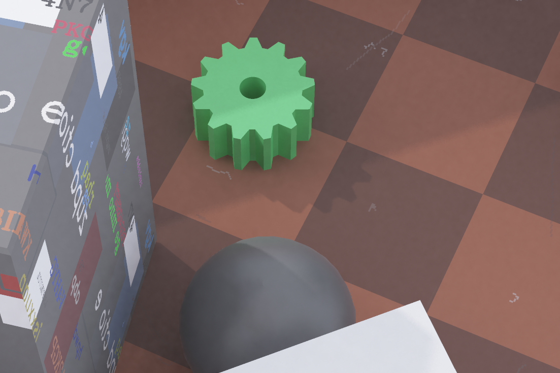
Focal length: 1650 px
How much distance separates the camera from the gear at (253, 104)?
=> Around 407 millimeters.
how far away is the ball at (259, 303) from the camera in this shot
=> About 351 millimeters.
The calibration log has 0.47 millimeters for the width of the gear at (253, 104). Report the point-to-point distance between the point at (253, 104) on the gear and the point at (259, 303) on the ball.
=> Just about 72 millimeters.
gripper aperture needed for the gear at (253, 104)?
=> Roughly 30 millimeters. The 0.47 millimeters figure must have the wrong number or unit.
